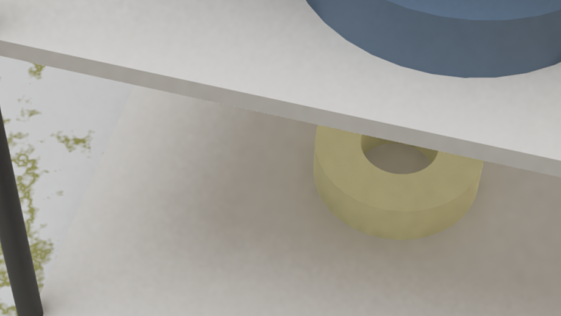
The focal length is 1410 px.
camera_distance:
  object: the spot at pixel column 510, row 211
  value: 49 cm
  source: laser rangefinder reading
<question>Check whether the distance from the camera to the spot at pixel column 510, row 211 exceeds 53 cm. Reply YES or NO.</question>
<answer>NO.</answer>
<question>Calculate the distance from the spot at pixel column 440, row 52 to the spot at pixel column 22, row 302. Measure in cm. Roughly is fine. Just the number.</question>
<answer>17</answer>
